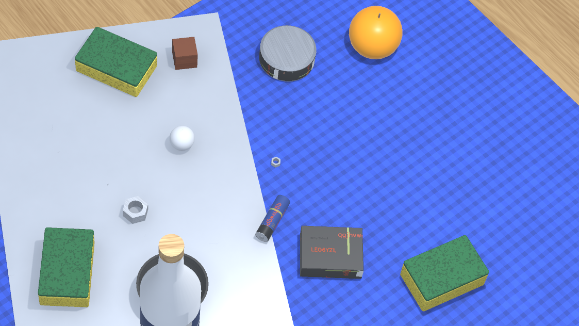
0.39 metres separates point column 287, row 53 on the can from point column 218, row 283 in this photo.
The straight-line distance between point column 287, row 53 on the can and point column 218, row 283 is 0.39 metres.
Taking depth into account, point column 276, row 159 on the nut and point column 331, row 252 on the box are 0.18 metres apart.
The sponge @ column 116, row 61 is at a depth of 2.19 metres.
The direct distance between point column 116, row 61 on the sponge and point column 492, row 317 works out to 0.67 metres.
